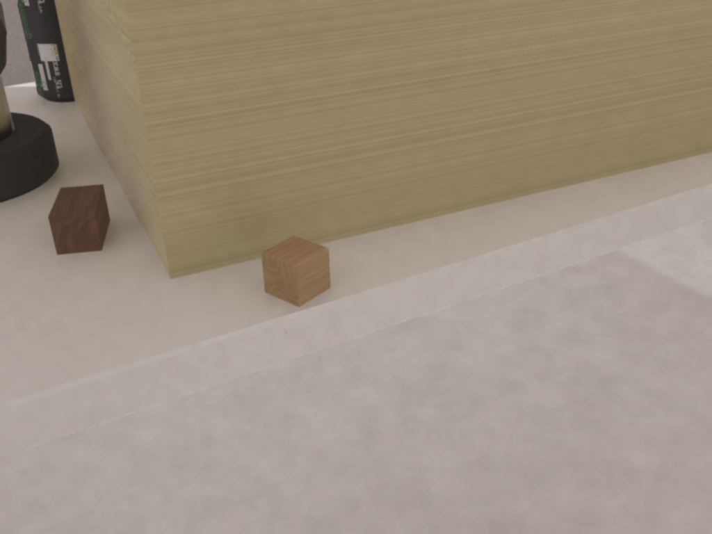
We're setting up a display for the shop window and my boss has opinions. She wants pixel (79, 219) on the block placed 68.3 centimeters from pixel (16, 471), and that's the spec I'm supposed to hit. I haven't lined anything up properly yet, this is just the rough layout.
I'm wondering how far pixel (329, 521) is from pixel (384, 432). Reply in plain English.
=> Approximately 20.7 centimeters.
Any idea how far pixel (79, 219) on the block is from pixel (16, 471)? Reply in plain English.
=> approx 88.5 centimeters
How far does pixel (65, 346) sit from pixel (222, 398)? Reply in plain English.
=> Around 97.9 centimeters, point to point.
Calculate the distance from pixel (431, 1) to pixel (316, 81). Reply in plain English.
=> roughly 8.4 centimeters
